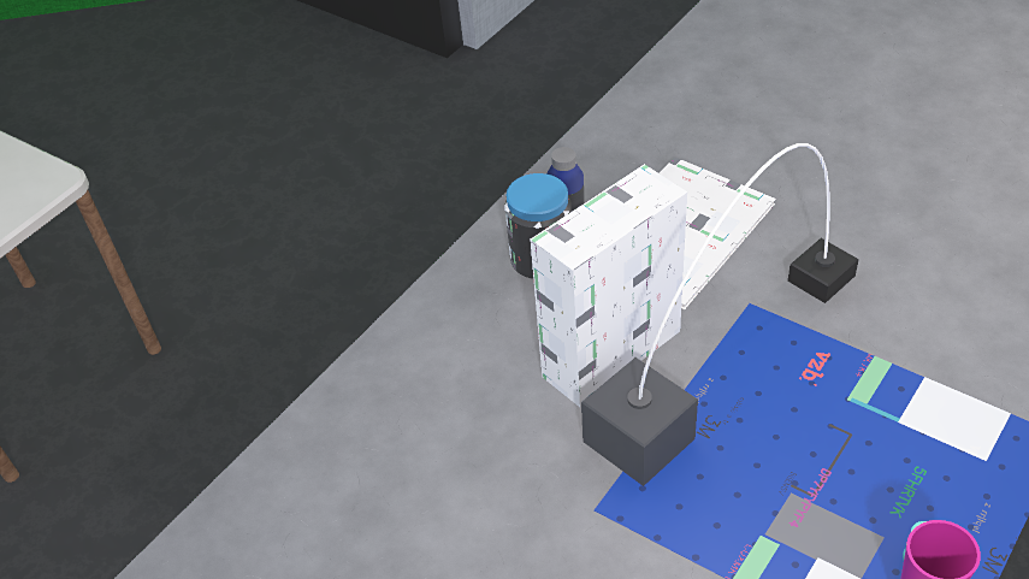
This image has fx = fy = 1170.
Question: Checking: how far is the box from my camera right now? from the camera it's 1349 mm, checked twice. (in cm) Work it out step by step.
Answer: Distance from the camera ≈ 134.9 cm (your figure)
There's nothing to calculate: the depth is 134.9 cm.
